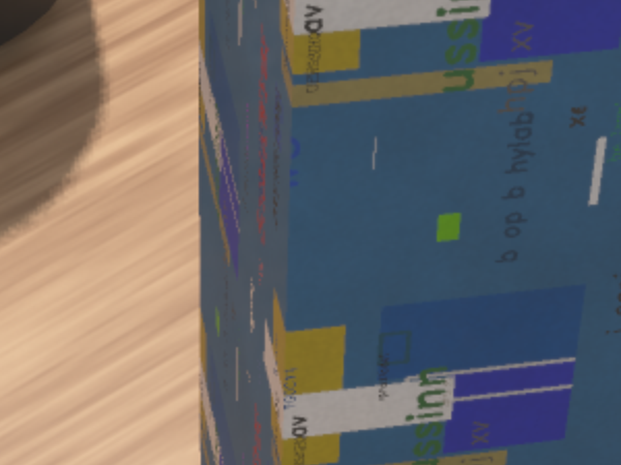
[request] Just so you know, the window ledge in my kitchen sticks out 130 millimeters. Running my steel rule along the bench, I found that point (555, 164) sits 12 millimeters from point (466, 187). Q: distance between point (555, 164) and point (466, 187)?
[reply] Between point (555, 164) and point (466, 187), the distance is 12 millimeters.
